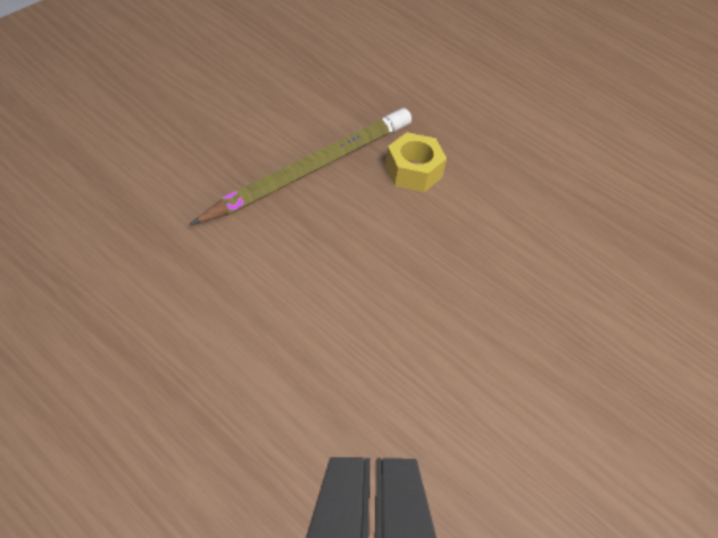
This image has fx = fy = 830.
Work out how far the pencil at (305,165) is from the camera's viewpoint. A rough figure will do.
around 40 centimeters
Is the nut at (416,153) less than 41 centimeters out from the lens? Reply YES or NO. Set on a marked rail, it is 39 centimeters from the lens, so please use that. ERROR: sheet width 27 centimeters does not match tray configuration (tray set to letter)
YES
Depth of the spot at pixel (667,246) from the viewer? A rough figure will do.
around 37 centimeters
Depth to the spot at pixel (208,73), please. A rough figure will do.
around 42 centimeters
